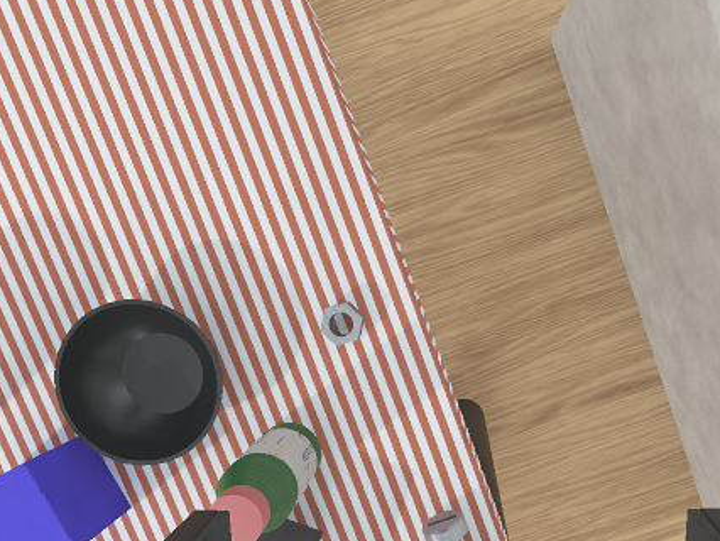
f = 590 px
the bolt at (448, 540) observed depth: 0.369 meters.
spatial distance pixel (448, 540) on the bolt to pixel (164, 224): 0.283 meters.
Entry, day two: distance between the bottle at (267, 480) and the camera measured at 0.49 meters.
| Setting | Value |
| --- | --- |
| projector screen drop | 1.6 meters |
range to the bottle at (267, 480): 0.49 meters.
